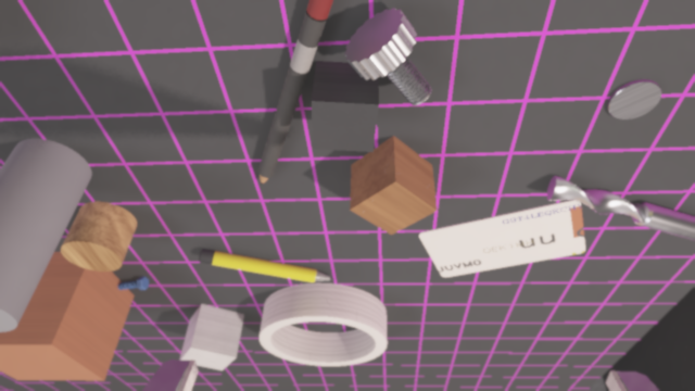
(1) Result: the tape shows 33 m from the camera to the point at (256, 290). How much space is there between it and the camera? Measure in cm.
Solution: 33 m can't be right. It looks like about 33 centimeters.
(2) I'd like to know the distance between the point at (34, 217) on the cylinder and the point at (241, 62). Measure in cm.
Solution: Around 11.1 centimeters.
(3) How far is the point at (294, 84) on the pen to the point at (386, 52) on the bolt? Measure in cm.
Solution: That's roughly 4.4 centimeters.
